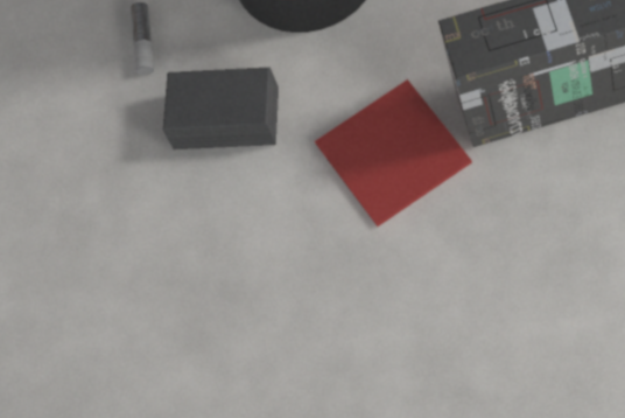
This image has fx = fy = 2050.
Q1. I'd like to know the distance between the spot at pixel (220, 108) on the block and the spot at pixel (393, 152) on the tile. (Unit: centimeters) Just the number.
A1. 9.9

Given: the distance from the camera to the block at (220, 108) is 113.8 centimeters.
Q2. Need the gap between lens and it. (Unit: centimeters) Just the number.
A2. 113.8

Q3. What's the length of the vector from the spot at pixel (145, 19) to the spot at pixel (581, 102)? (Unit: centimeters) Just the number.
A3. 26.2

